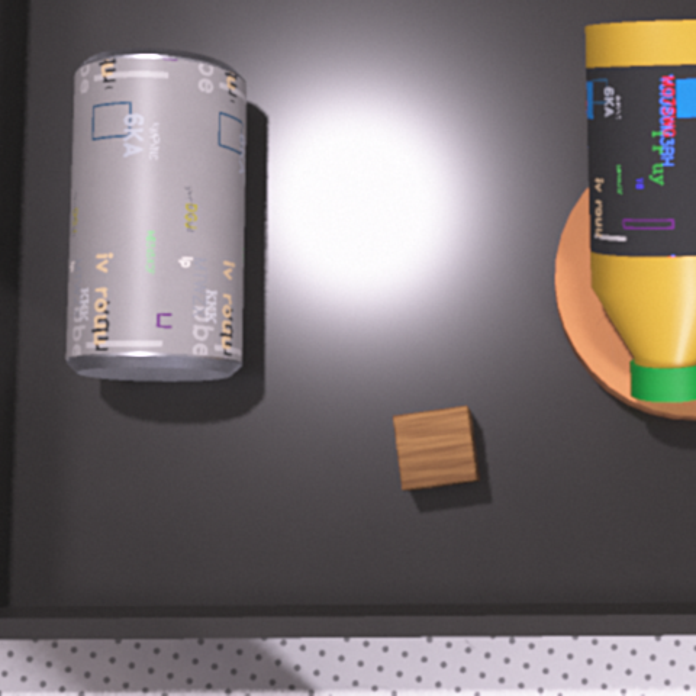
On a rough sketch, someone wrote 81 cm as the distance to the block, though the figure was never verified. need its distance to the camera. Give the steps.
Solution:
Physical span ≈ 3.1 cm
Opposite edges: (397, 453), (474, 443)
Span in pixels = √((474 − 397)² + (453 − 443)²) = 78 px
Focal length ≈ 1490 px
Depth = focal length × physical span ÷ span in pixels = 1490 × 3.1 ÷ 78 = 59.2 cm
